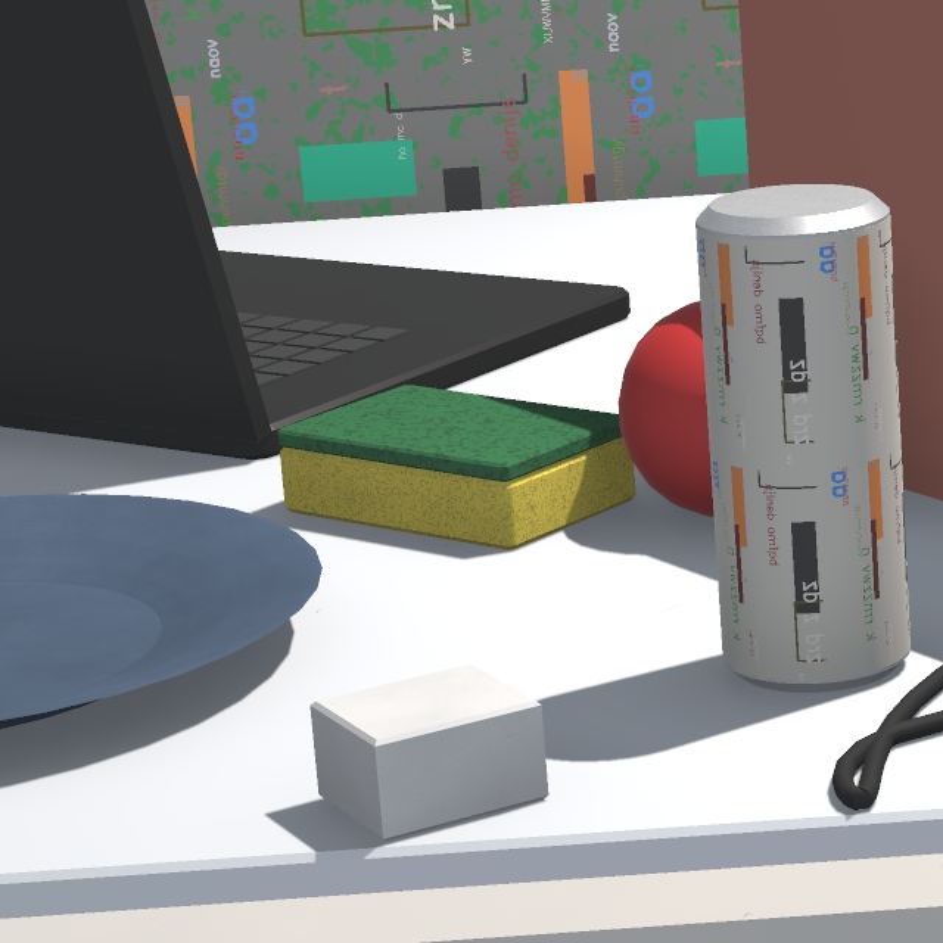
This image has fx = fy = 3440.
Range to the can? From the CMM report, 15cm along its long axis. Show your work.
Real size = 15.0 cm (given)
Opposite edges: (791, 184), (815, 692)
Apparent size = √((815 - 791)² + (692 - 184)²) = 509 px
Distance = focal length × real size / apparent size = 3440 × 15.0 / 509 = 101.4 cm
